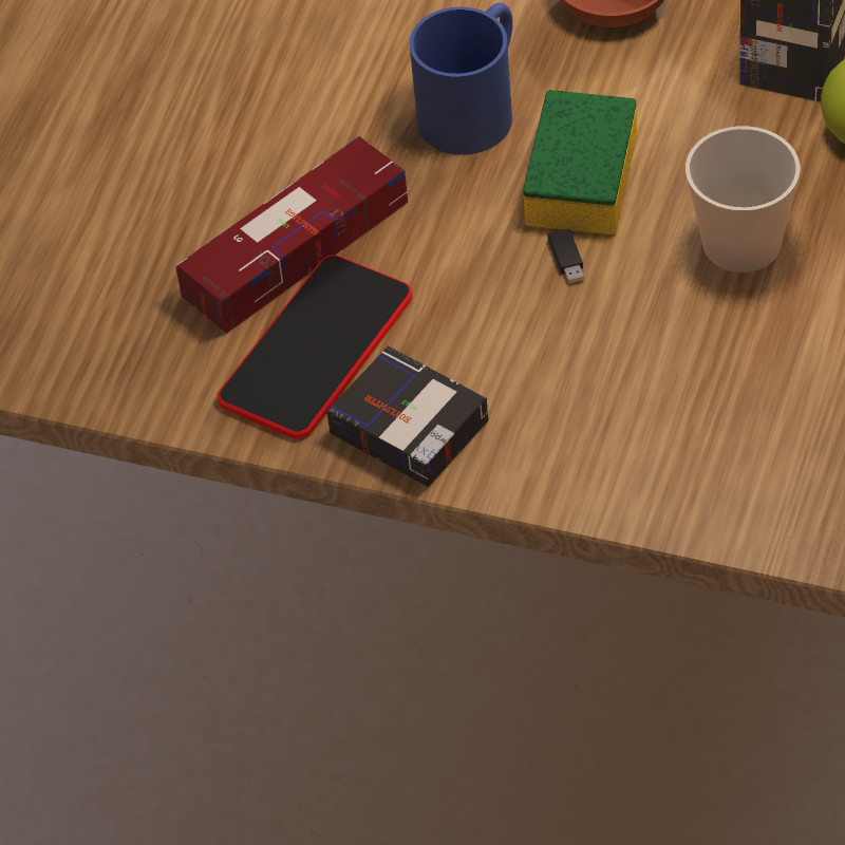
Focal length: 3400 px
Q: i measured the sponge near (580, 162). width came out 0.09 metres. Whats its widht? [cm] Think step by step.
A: Actual span = 9.0 cm (your figure)
No estimate is needed, so the answer is 9.0 cm.
